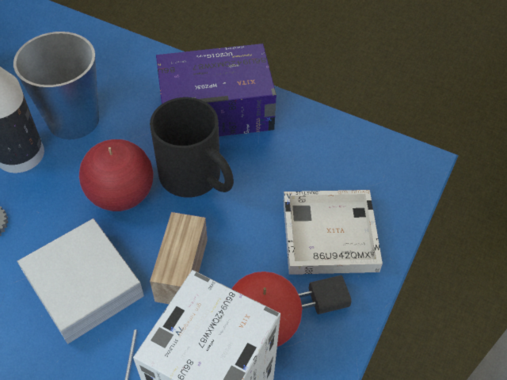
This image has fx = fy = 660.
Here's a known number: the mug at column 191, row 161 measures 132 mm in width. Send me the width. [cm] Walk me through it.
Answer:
Real size = 13.2 cm (given)
So the width is 13.2 cm.
